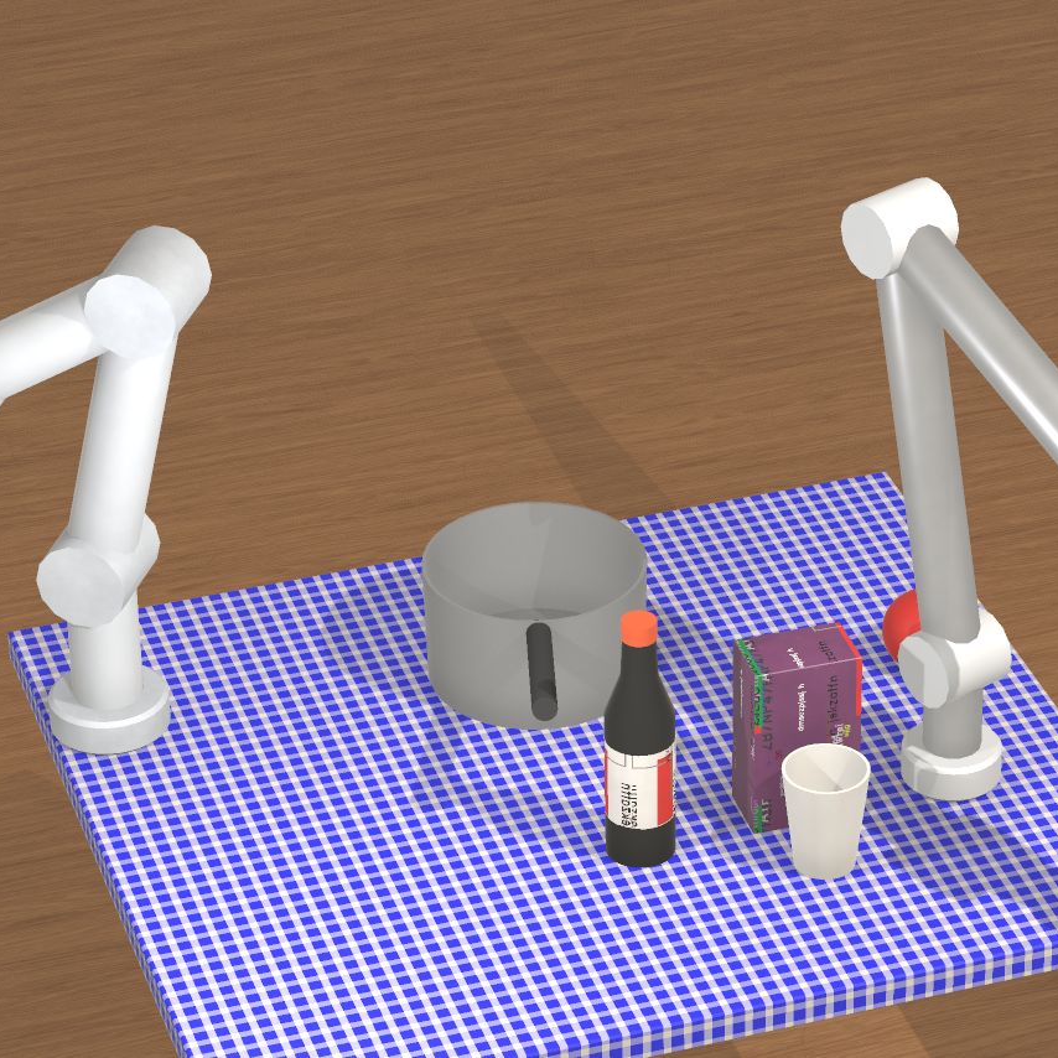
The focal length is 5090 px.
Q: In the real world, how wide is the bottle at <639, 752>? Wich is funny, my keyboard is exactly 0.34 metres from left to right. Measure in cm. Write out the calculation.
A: Depth ≈ 426.0 cm
Endpoints: (605, 739), (674, 739)
Size in the image = 674 - 605 = 69 px
Real size = depth × size in the image / focal length = 426.0 × 69 / 5090 = 5.8 cm
